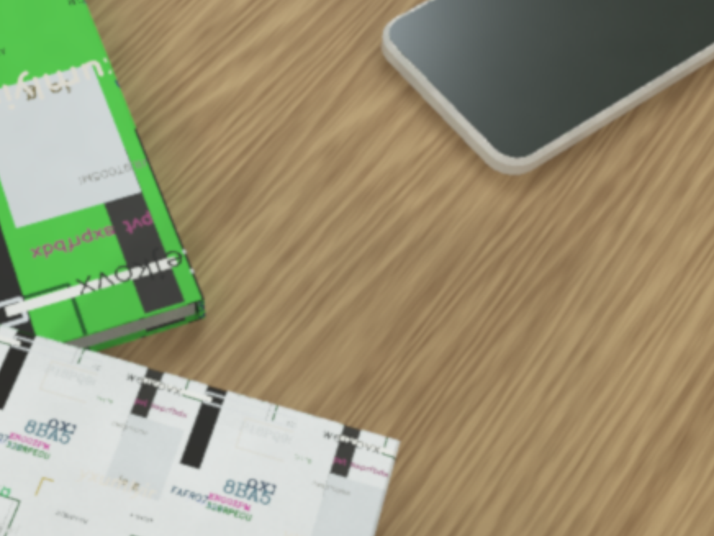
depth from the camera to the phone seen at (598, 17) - 475 mm
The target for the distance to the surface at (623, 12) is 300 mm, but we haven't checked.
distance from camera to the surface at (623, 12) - 477 mm
